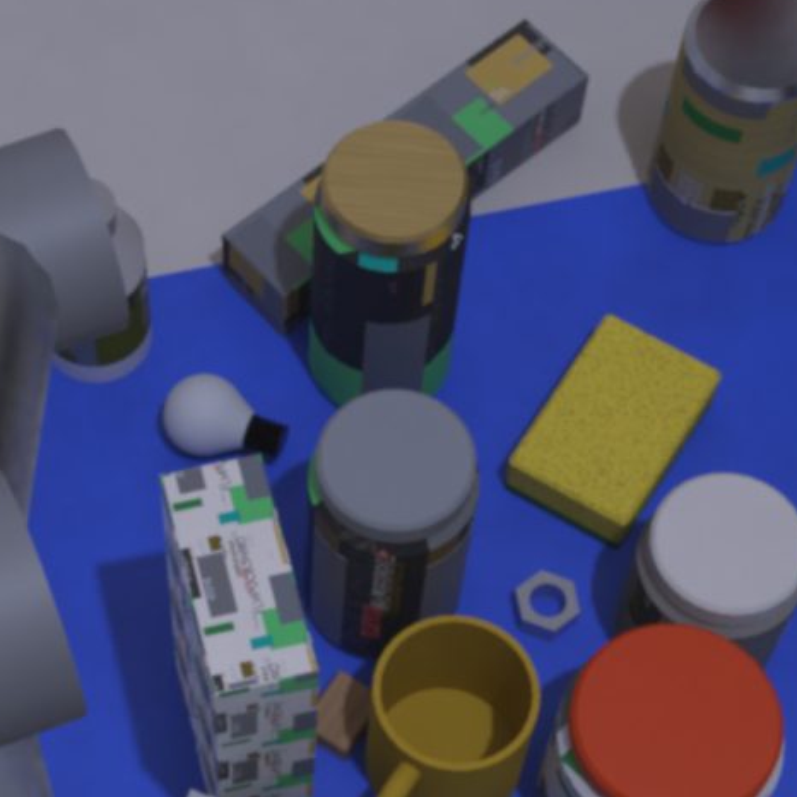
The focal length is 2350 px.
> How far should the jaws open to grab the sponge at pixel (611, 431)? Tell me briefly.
About 2.4 in across.
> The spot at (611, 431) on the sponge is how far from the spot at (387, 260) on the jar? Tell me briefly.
I get 6 in.
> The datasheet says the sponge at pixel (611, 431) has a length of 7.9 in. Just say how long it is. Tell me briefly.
No need to estimate: it's 7.9 in.
